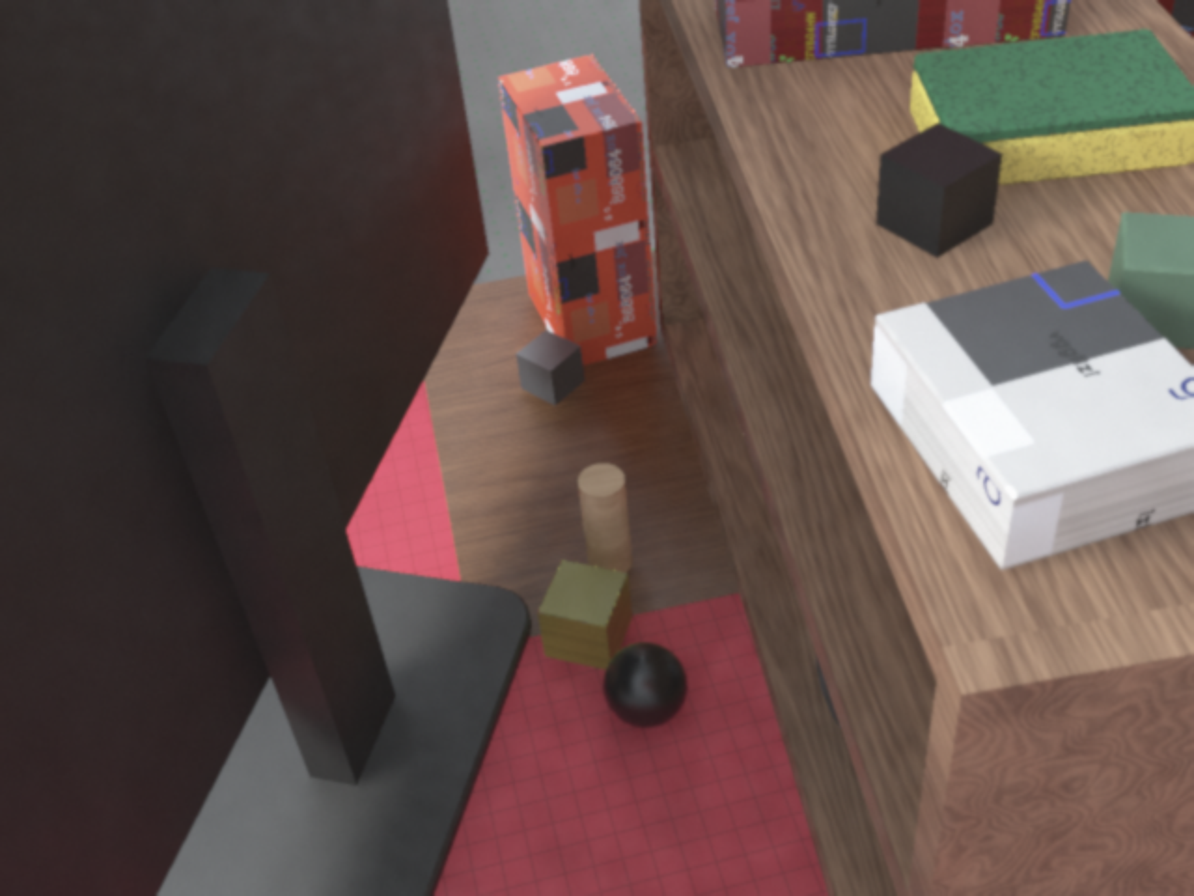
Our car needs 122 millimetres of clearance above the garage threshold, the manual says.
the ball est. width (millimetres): 41
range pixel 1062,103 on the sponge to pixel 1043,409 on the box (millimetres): 178
